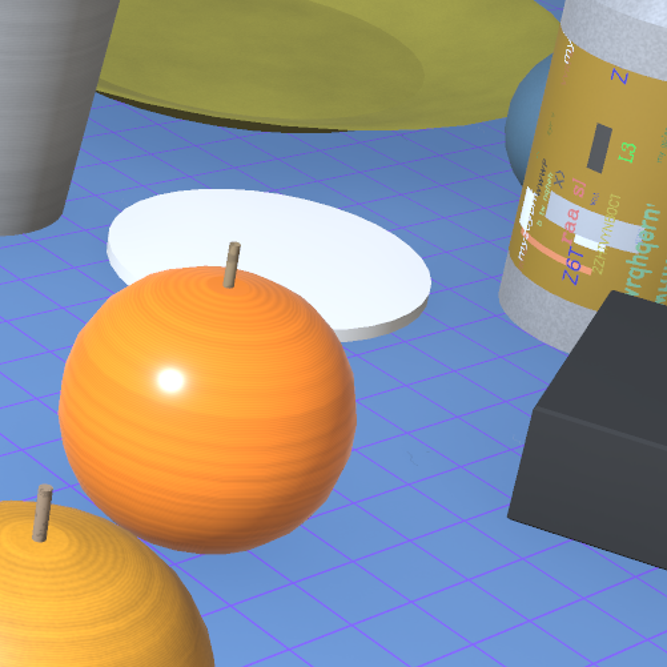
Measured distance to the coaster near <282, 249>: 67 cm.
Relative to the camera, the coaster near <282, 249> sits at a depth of 67 cm.
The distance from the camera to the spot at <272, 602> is 50 cm.
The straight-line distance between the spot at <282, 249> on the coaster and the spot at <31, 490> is 16 cm.
